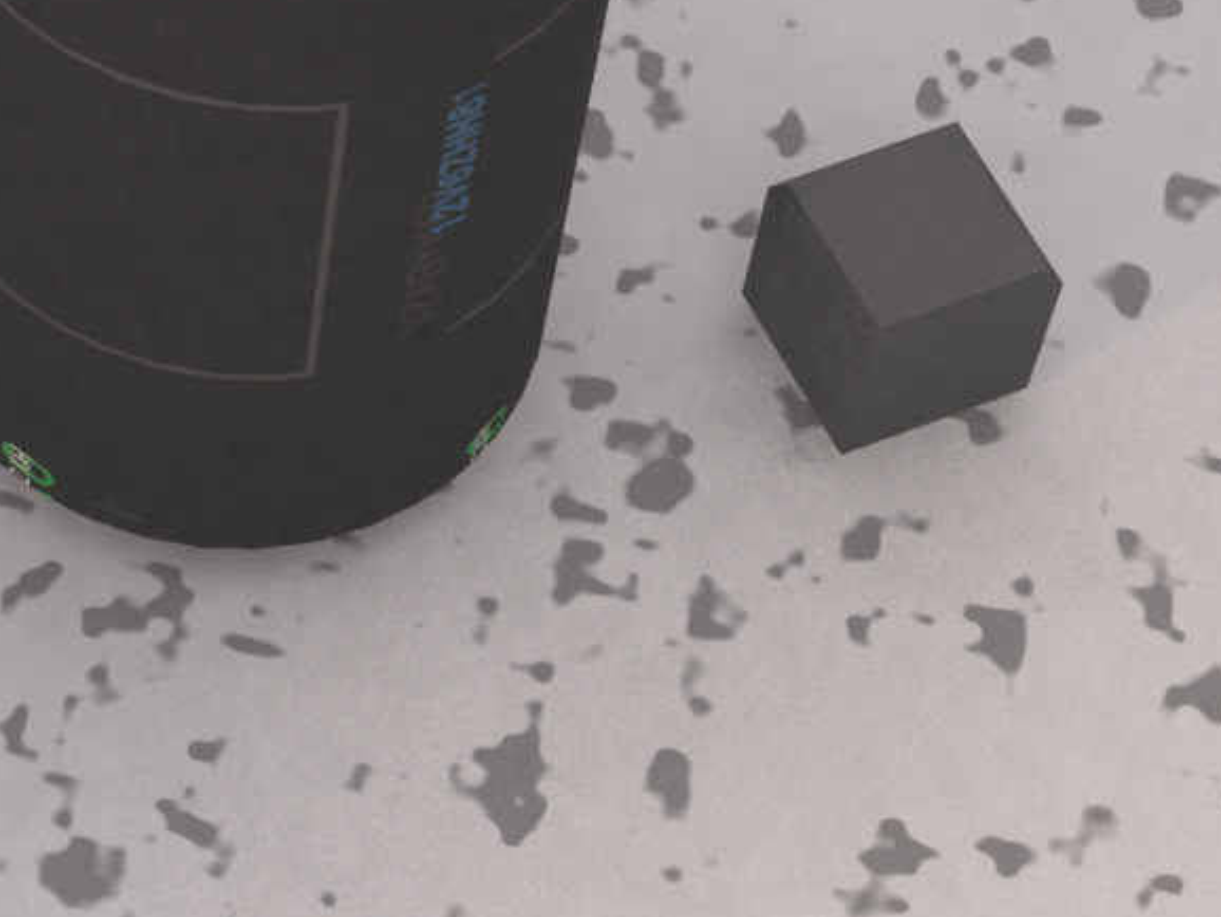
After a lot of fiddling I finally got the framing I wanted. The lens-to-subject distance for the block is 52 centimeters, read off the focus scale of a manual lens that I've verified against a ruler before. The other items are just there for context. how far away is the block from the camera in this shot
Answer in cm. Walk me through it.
Depth = 52.0 cm, as given
Answer: 52.0 cm
